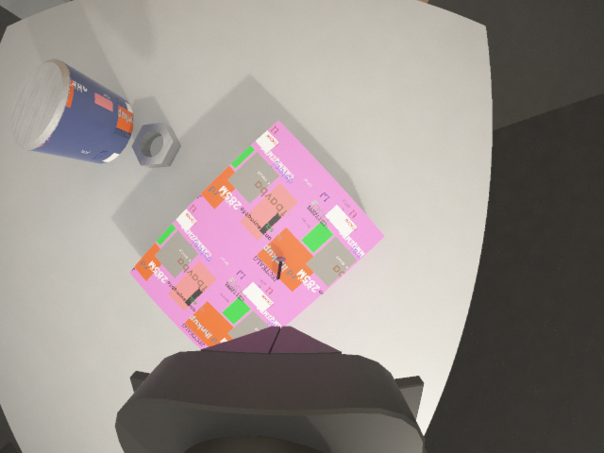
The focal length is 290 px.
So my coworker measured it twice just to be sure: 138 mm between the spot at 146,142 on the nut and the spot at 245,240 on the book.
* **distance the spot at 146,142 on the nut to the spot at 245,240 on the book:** 138 mm
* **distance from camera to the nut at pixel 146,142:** 243 mm
